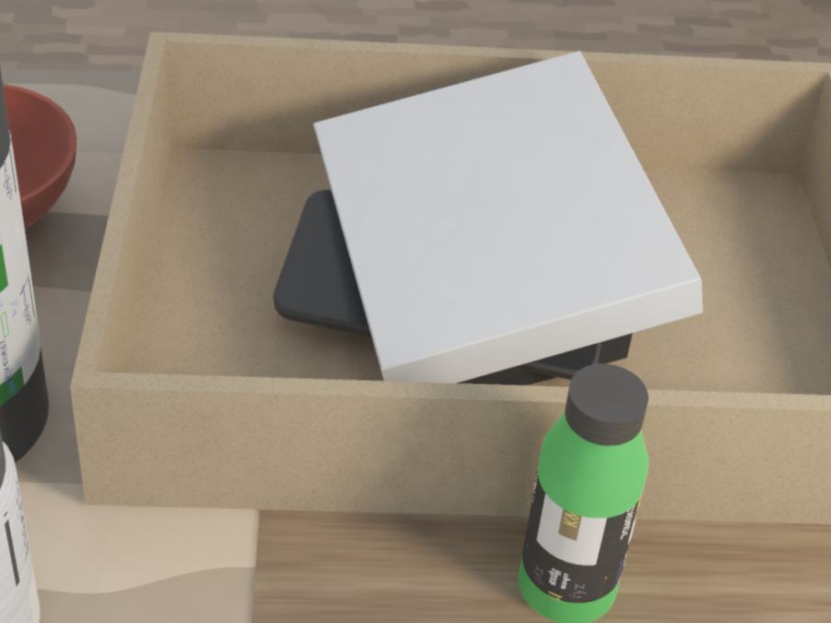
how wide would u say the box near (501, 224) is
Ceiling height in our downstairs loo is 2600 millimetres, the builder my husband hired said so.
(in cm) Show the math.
Distance from the camera: about 67.9 cm
Edge pixels: (352, 262), (648, 180)
Size in the image = sqrt((648 - 352)^2 + (262 - 180)^2) = 307 px
Focal length: about 1450 px
Actual size = distance from the camera * size in the image / focal length = 67.9 * 307 / 1450 = 14.4 cm
